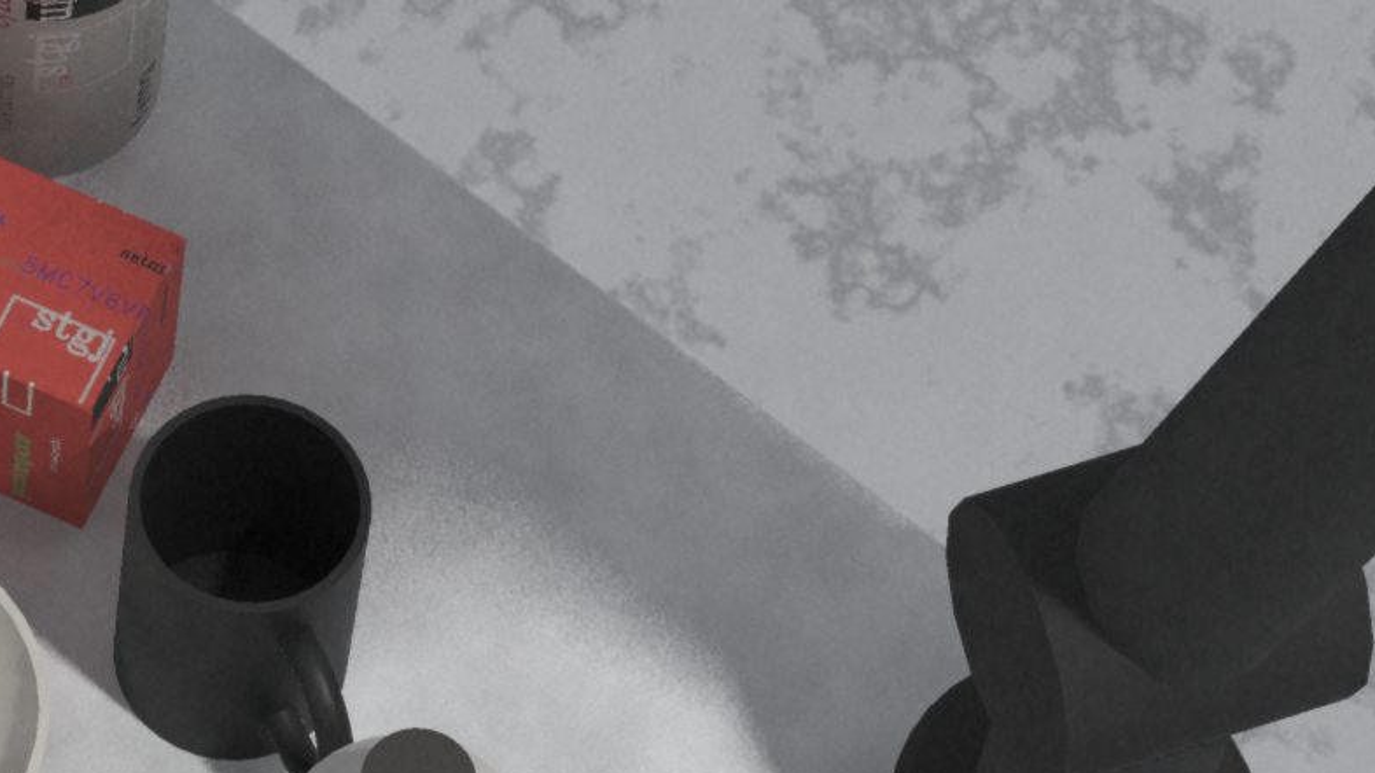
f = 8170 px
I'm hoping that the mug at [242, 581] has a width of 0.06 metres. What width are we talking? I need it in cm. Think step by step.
Depth ≈ 219.0 cm
Edges: (120, 577), (357, 596)
Span in the image = sqrt((357 - 120)^2 + (596 - 577)^2) = 238 px
True span = depth * span in the image / focal length = 219.0 * 238 / 8170 = 6.4 cm
